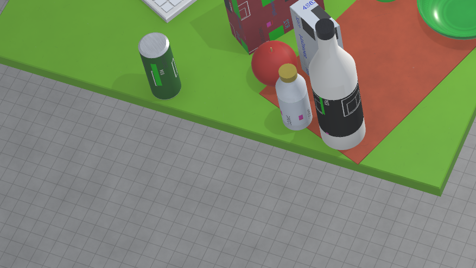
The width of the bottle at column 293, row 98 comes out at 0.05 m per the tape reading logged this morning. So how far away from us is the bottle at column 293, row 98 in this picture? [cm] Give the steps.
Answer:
Real span ≈ 5.0 cm (given)
Endpoints: (278, 100), (307, 93)
Apparent span = √((307 - 278)² + (100 - 93)²) = 30 px
Focal length ≈ 1950 px
Distance = focal length × real span / apparent span = 1950 × 5.0 / 30 = 325.0 cm
